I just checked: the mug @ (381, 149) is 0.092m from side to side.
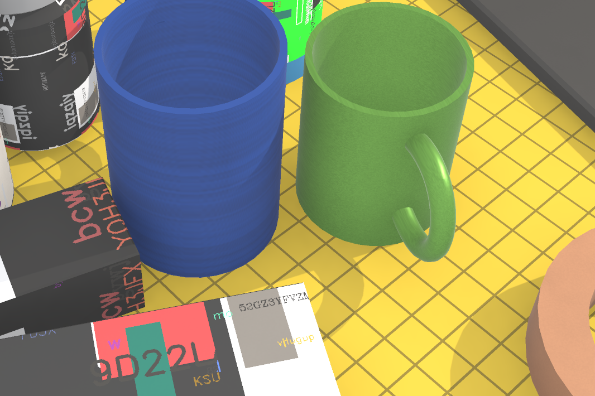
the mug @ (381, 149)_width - 0.092m
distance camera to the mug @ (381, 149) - 0.598m
